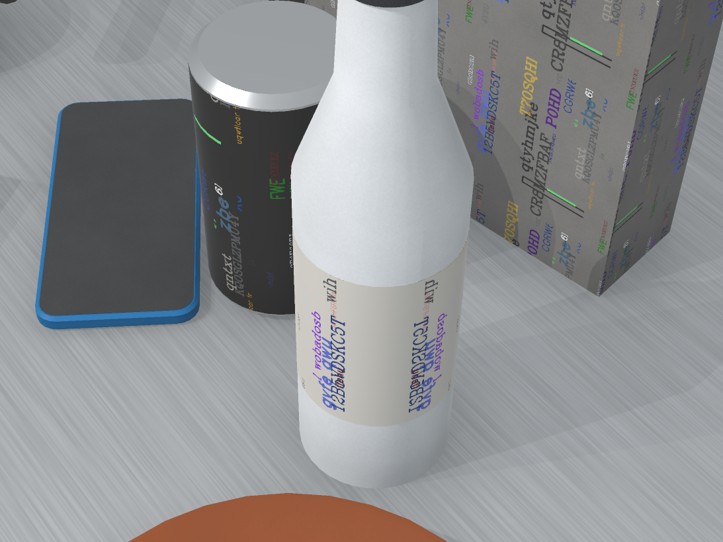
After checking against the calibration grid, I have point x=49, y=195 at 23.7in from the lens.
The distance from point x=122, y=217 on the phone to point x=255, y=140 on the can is 4.8in.
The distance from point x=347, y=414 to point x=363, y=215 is 3.8in.
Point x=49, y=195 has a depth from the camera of 23.7in.
